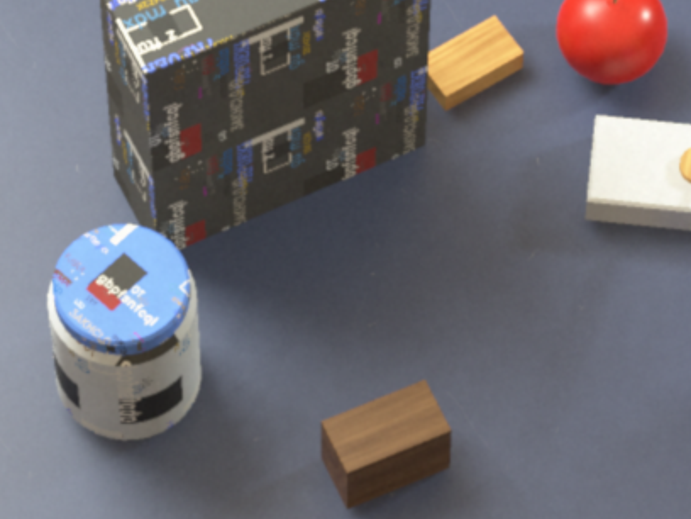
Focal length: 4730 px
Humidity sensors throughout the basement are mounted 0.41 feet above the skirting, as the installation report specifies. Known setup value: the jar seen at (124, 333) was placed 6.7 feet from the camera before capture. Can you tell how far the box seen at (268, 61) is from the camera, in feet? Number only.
6.8
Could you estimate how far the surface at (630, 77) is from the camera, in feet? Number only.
7.2
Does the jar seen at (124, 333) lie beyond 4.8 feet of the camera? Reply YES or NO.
YES.
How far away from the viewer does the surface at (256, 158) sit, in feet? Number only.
7
